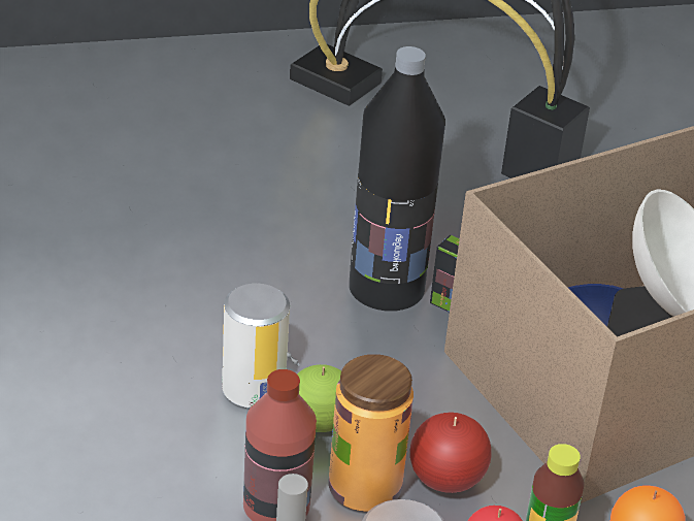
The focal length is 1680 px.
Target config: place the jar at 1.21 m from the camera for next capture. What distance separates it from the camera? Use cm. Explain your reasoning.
True size ~ 16.1 cm
Opposite edges: (361, 510), (378, 355)
Size in pixels = sqrt((378 - 361)**2 + (510 - 355)**2) = 156 px
Distance from the camera = focal length * true size / size in pixels = 1680 * 16.1 / 156 = 173.4 cm
